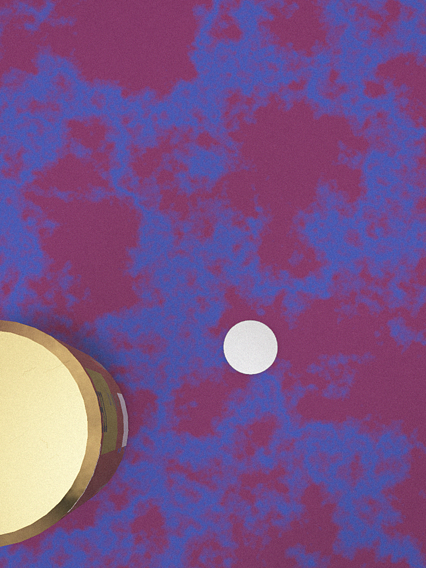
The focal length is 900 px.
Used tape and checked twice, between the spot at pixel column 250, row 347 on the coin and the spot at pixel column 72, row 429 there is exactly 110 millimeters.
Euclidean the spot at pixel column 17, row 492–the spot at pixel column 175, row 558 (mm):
106
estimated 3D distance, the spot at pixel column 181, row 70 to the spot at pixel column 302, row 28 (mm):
52
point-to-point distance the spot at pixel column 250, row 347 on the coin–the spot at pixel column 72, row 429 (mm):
110
